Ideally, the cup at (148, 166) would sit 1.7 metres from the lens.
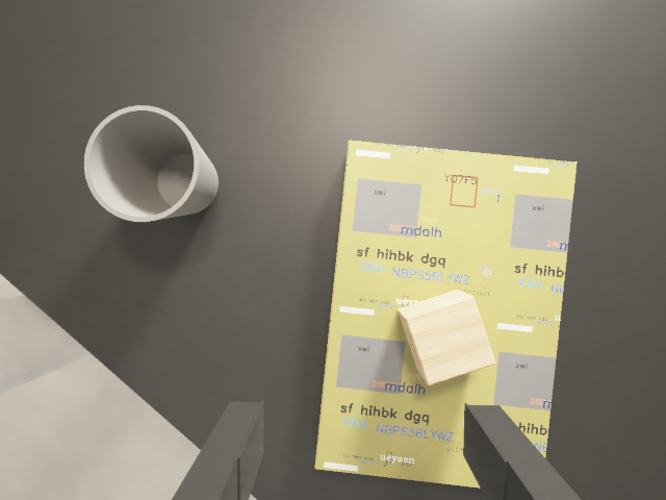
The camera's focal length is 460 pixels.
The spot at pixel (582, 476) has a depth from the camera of 0.345 metres.
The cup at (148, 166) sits 0.333 metres from the camera.
